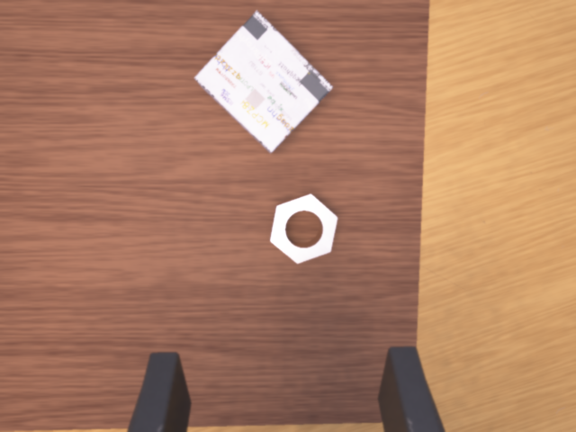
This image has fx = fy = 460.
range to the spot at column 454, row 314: 323mm
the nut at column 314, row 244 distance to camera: 292mm
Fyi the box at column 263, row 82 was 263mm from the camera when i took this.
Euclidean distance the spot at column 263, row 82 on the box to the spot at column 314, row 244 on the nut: 104mm
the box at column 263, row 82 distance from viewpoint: 263mm
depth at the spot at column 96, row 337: 309mm
